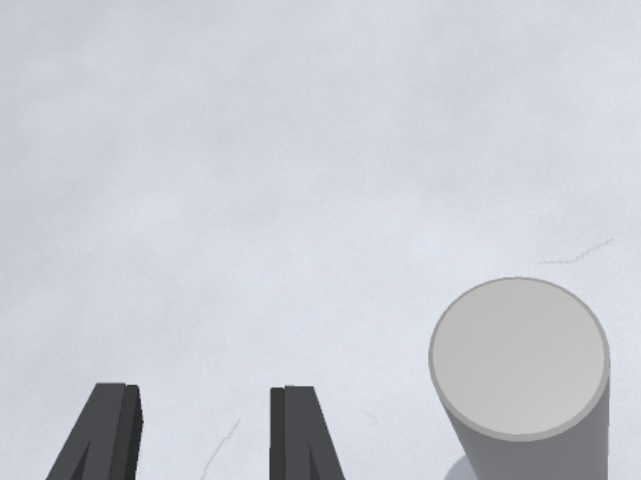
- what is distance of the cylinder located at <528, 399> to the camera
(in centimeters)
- It's roughly 13.7 cm from the lens.
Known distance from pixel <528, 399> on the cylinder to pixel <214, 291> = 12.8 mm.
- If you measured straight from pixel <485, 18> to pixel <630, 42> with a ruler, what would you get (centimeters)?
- Looks like 4 cm.
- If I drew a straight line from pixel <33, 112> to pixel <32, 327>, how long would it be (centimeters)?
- About 8.1 cm.
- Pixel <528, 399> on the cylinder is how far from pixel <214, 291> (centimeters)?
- That 12.8 mm doesn't fit this picture. I'd estimate 12.8 cm.
